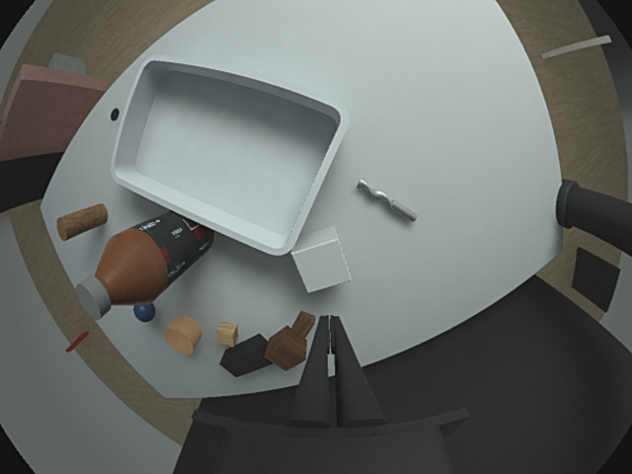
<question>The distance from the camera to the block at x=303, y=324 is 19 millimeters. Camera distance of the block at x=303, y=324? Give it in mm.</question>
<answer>19 millimeters can't be right. It looks like about 285 millimeters.</answer>
